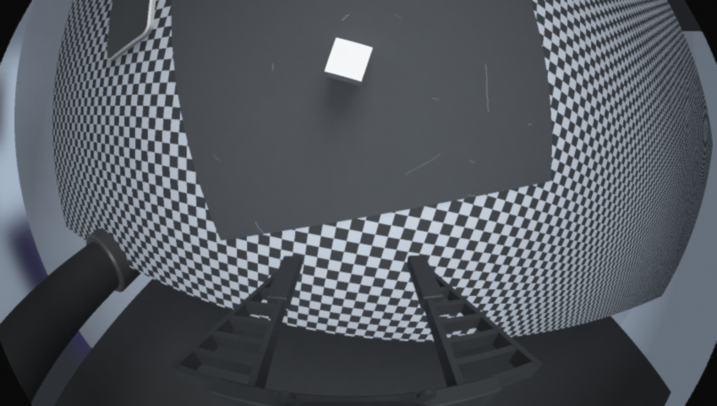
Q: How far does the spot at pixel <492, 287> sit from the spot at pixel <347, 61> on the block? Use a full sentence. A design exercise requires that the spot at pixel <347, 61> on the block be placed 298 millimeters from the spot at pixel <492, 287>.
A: Measured point to point, the spot at pixel <347, 61> on the block and the spot at pixel <492, 287> are 238 millimeters apart.
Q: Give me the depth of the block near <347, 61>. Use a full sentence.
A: Measured from the camera, the block near <347, 61> is 120 millimeters away.
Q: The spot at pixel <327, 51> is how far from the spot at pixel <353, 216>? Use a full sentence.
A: Taking depth into account, the spot at pixel <353, 216> and the spot at pixel <327, 51> are 120 millimeters apart.
